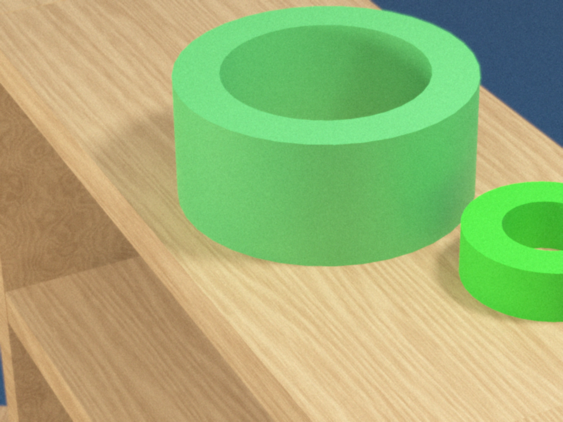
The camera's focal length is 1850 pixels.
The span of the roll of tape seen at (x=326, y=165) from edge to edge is 10.7 cm.
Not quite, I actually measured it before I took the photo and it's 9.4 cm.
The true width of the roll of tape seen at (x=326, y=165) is 9.4 cm.
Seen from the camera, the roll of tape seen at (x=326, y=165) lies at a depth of 54.2 cm.
